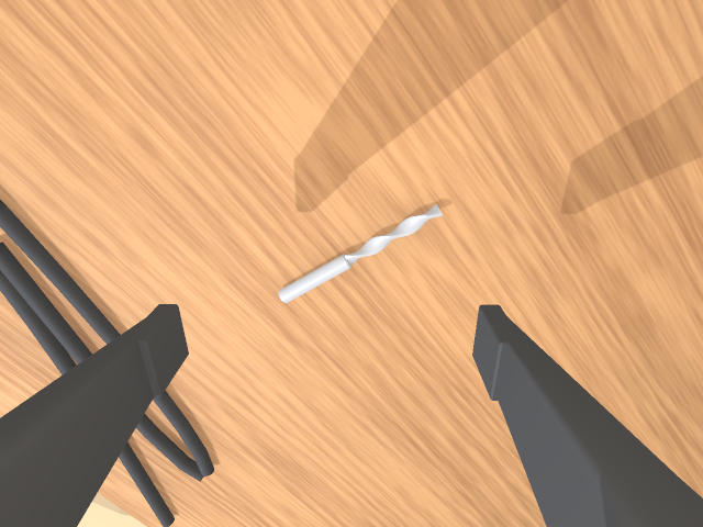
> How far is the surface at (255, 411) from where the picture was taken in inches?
7.6 inches.
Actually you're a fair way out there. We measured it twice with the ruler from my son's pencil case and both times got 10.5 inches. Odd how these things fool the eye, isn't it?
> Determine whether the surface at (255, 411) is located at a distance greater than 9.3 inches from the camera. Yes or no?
yes
